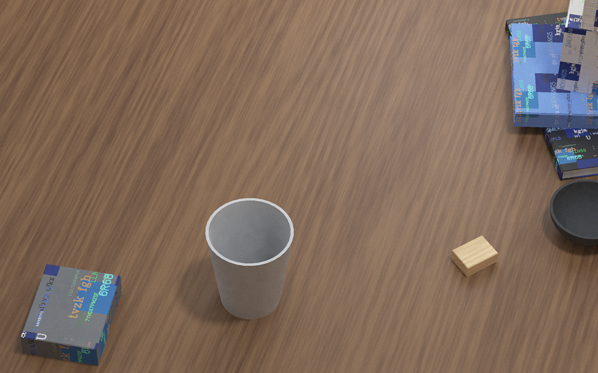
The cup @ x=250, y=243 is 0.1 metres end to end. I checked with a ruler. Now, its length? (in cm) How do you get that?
True span ≈ 10.0 cm, as given
There's nothing to calculate: the length is 10.0 cm.
